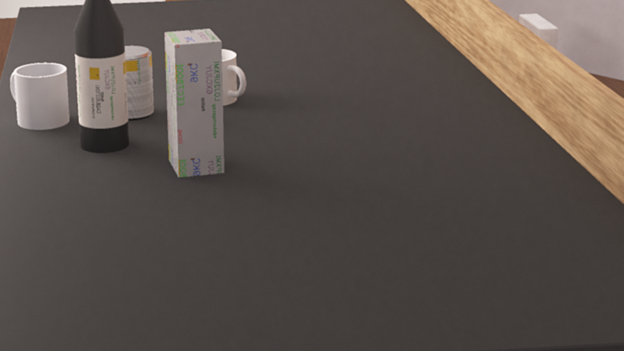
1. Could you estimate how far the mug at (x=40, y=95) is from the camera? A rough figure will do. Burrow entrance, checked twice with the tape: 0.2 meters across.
About 2 meters.
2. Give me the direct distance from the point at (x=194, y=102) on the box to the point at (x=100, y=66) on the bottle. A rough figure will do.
About 0.2 meters.
